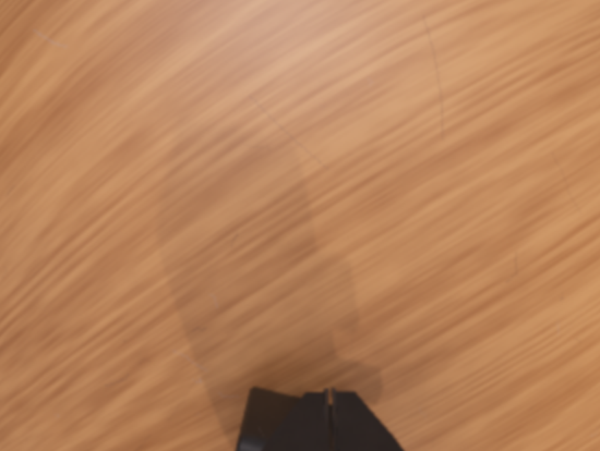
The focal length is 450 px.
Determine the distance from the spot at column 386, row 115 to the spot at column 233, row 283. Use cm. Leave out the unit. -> 7.3
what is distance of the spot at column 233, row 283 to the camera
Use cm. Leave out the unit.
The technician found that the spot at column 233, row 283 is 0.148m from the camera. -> 14.8
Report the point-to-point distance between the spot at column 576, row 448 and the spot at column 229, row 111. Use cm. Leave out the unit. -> 20.1
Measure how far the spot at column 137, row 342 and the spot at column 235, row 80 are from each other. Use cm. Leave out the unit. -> 9.8
